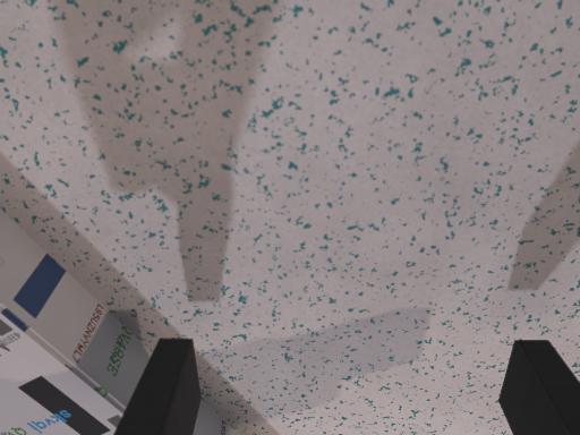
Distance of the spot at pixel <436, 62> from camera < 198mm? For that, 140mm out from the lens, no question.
Yes.
